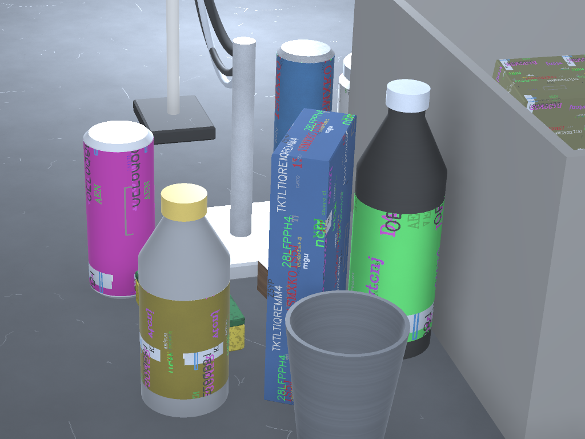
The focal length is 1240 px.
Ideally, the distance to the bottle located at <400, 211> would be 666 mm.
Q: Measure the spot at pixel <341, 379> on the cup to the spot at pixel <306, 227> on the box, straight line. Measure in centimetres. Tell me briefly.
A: Just about 10.4cm.
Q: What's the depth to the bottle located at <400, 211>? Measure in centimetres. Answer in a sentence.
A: It's about 86.6cm away.
